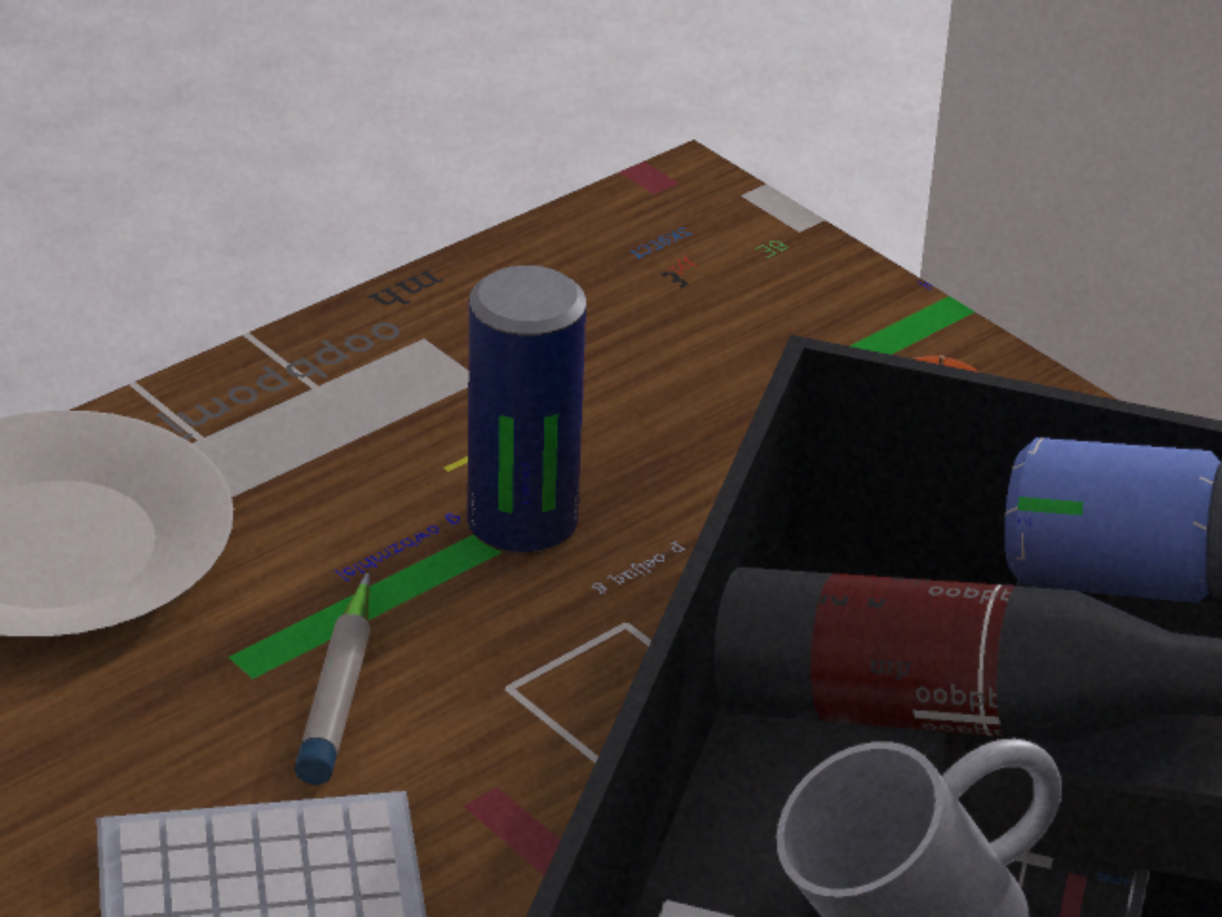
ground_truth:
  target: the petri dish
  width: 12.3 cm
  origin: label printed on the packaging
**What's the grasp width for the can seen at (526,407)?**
5.2 cm

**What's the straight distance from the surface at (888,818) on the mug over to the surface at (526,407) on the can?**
32.8 cm

